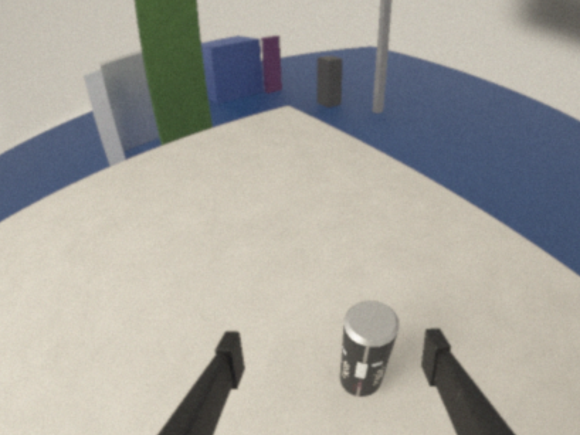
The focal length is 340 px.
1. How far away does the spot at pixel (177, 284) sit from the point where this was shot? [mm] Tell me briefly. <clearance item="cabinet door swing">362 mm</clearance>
About 531 mm from the camera.
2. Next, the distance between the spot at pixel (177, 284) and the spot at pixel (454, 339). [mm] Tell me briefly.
Estimated: 431 mm.
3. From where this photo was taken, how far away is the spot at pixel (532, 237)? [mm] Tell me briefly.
About 1472 mm.
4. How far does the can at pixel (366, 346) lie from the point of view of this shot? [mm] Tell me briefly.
About 283 mm.
